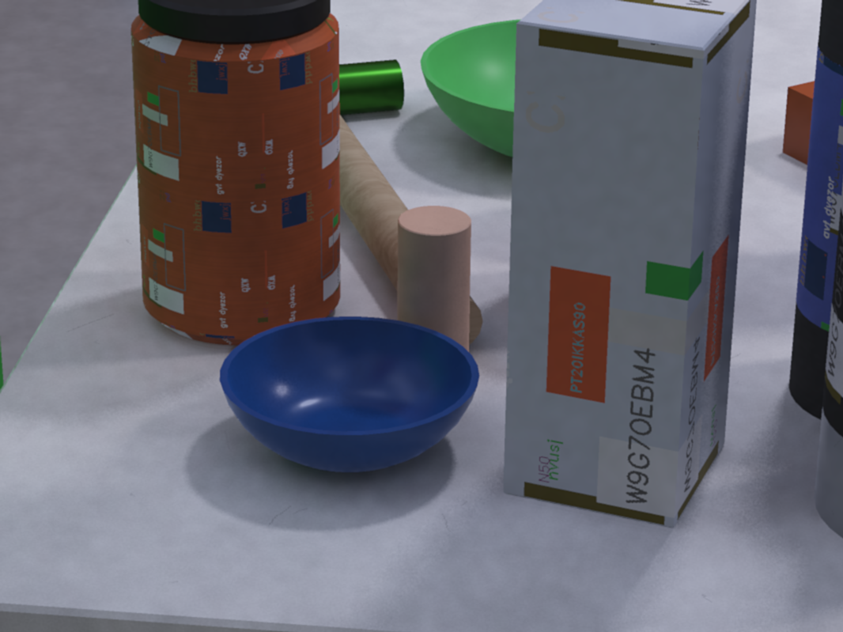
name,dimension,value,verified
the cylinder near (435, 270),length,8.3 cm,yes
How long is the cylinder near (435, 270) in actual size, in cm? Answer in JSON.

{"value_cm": 8.3}

